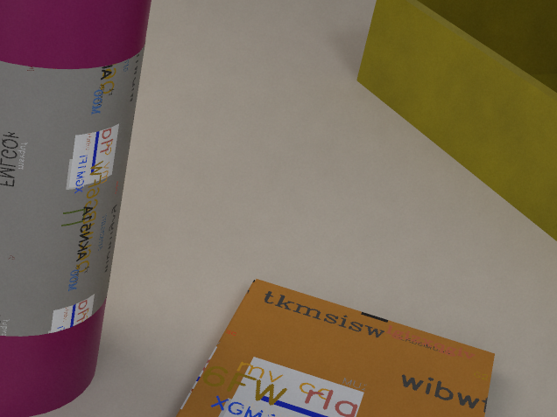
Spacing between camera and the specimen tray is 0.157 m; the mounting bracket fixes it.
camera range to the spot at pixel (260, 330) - 0.509 m
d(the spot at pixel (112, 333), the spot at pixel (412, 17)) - 0.352 m
